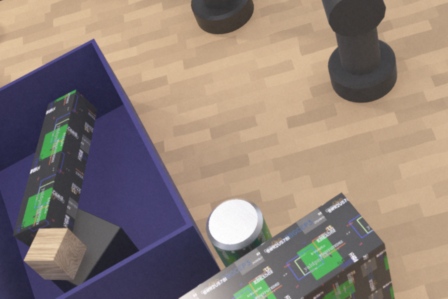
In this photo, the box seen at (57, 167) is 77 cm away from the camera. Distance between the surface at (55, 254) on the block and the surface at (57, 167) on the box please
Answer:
11 cm
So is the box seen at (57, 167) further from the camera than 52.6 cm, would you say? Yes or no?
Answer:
Yes
